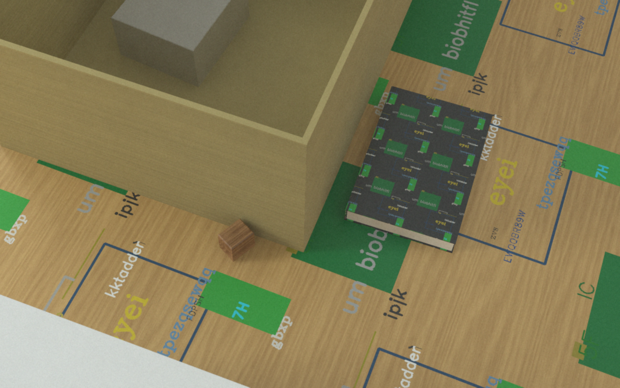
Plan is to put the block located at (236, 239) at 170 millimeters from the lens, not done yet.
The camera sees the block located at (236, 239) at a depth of 929 millimeters.
